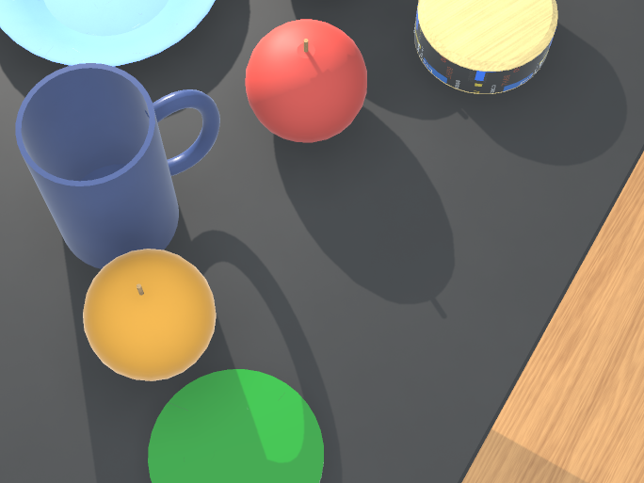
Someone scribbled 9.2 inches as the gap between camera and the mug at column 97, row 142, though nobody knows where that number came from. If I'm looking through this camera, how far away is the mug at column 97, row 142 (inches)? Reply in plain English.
The depth is 26.3 inches.
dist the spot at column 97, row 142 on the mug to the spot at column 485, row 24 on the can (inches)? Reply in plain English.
~9.6 inches
